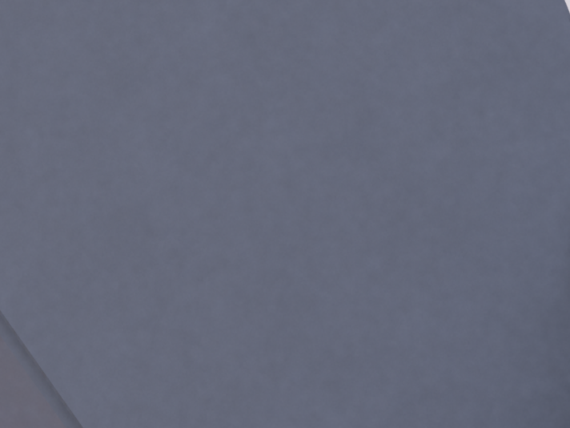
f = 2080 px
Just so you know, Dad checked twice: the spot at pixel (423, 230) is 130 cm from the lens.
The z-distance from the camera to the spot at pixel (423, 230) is 130 cm.
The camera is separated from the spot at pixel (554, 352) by 142 cm.
